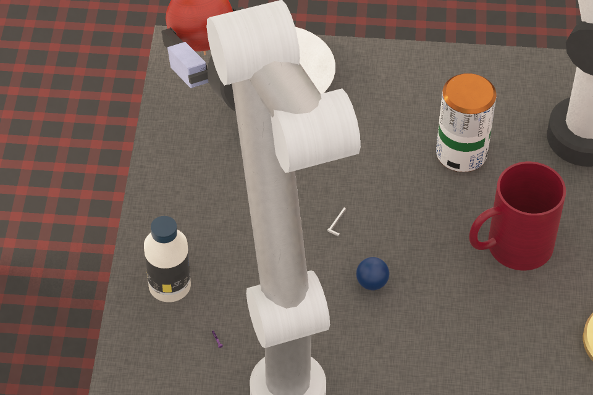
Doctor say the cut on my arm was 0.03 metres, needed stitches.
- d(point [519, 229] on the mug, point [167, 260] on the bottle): 0.42 metres
